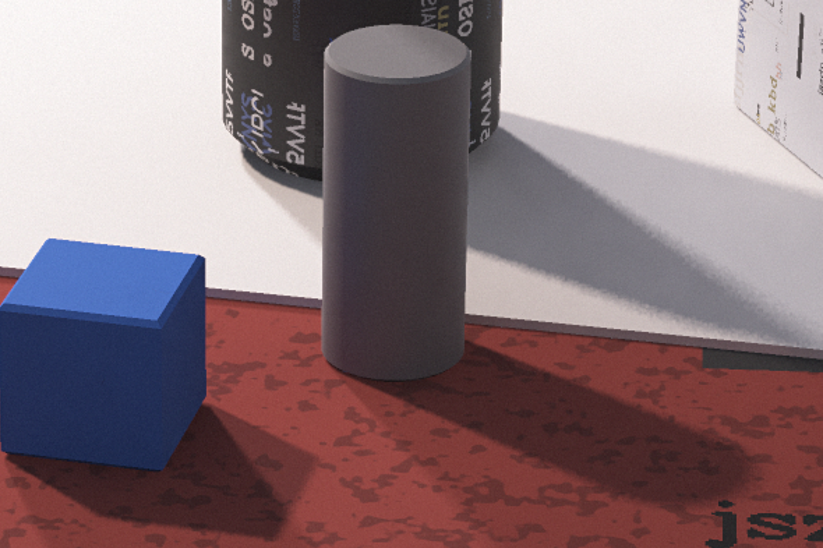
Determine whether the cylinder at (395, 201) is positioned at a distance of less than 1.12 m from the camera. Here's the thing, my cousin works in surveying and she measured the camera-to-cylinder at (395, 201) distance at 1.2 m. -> No.
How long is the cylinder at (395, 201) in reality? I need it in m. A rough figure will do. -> 0.09
